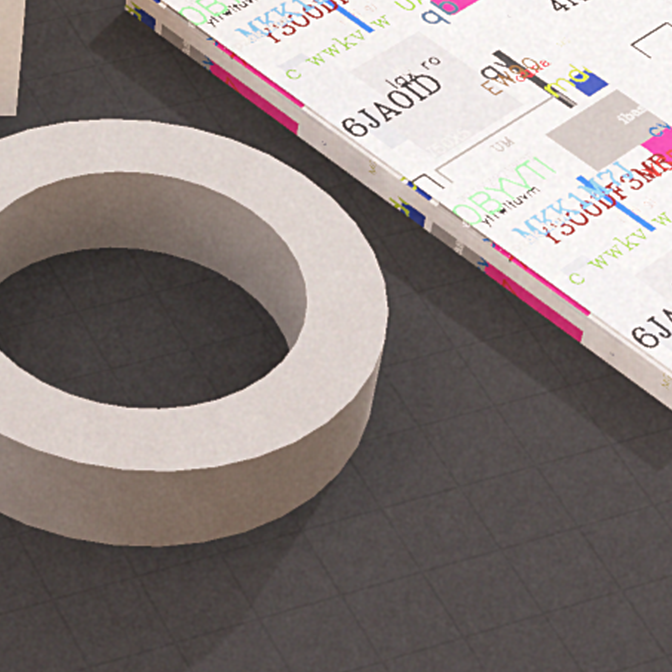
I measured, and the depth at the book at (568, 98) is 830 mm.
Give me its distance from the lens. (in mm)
830 mm.
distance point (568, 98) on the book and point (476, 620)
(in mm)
Approximately 168 mm.
